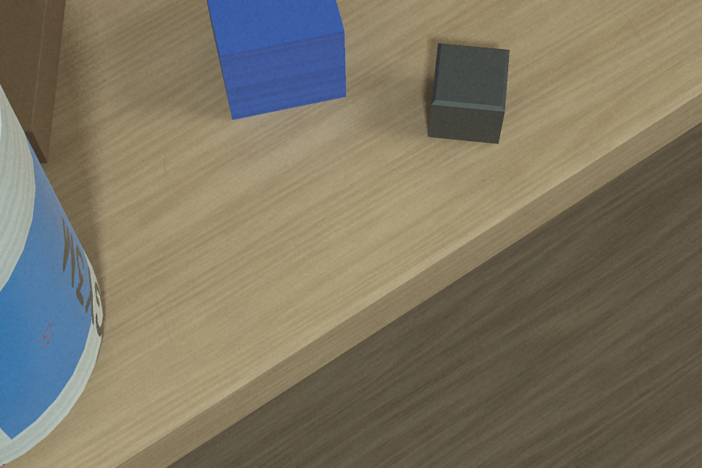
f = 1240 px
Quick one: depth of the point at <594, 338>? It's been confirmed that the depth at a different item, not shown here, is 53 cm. Roughly 130.4 cm from the viewpoint.
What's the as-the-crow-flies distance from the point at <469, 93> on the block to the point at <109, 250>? Estimated: 11.4 cm.
